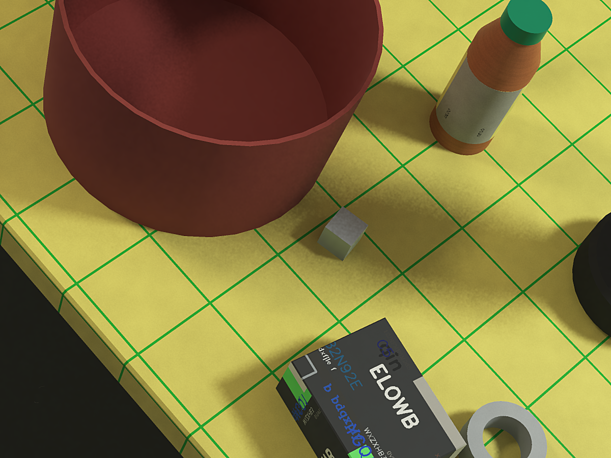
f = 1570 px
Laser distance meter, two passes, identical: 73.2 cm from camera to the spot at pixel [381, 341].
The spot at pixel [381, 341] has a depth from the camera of 73.2 cm.
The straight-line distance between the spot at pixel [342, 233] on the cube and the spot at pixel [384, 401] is 9.7 cm.
